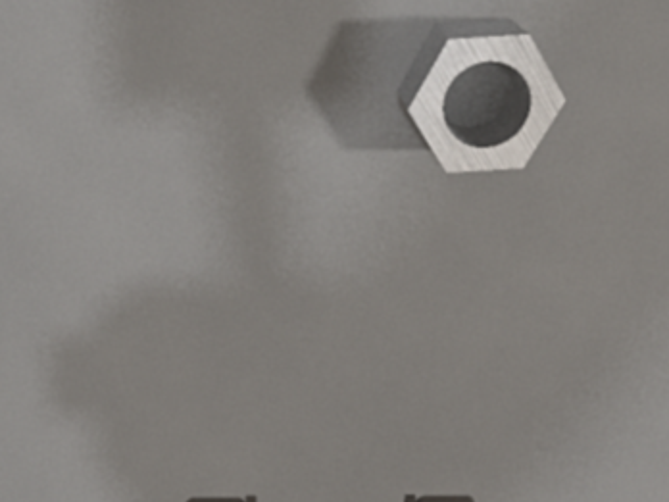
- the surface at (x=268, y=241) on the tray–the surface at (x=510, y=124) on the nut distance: 54mm
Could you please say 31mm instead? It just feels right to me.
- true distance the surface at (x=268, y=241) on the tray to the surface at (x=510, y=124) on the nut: 54mm
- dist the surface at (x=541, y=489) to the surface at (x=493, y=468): 13mm
